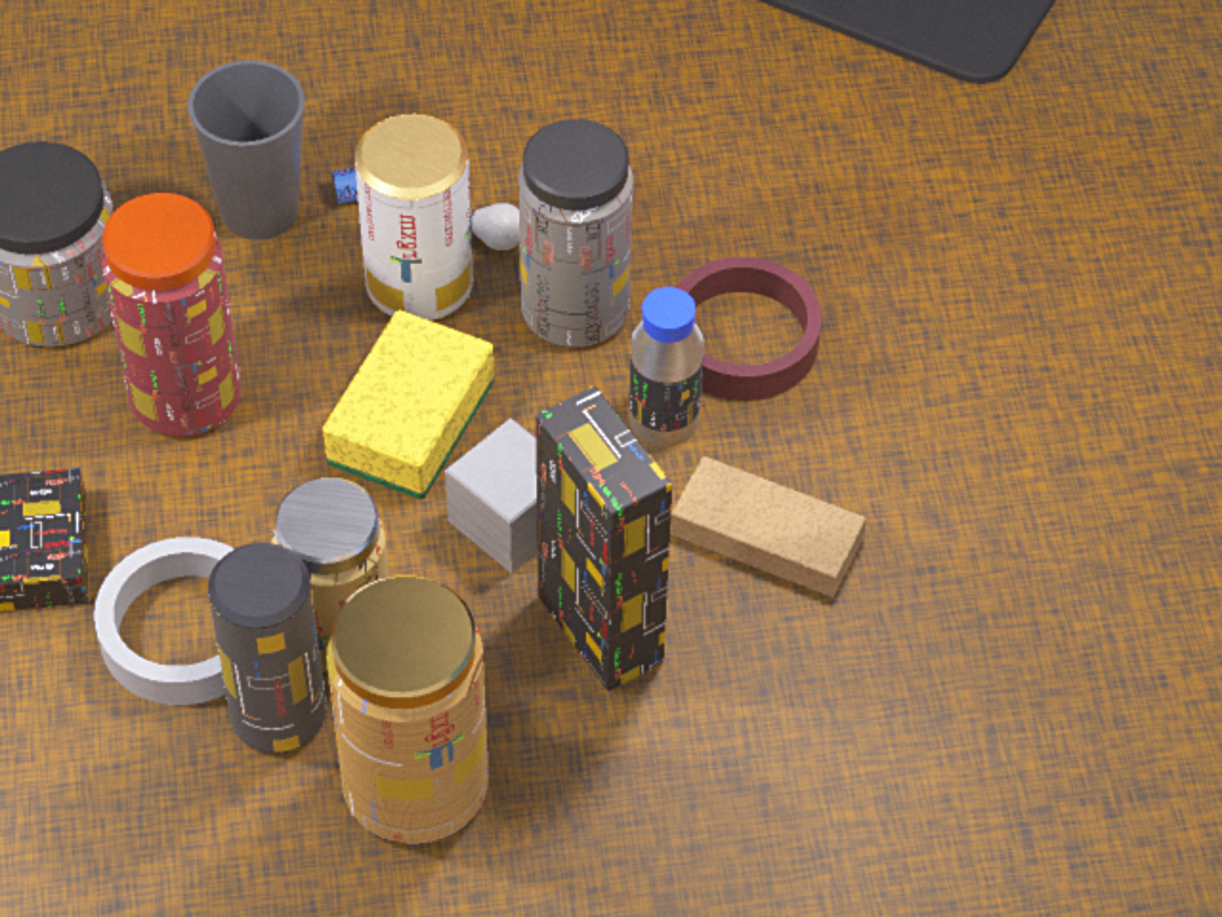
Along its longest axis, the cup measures 0.11 m.
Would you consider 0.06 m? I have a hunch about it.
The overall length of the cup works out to 0.11 m.
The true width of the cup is 0.06 m.
